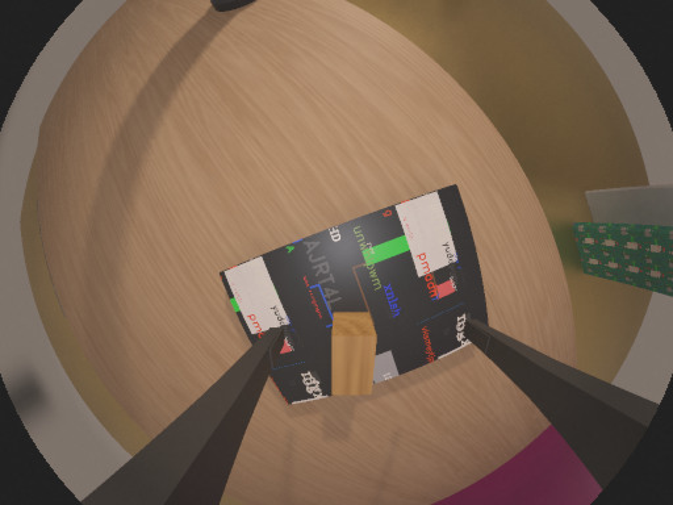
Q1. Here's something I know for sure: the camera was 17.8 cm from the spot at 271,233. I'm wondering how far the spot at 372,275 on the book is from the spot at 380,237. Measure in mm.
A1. 29 mm

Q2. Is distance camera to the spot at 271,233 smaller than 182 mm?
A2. Yes

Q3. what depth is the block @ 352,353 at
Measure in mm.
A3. 127 mm

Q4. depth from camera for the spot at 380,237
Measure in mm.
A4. 159 mm

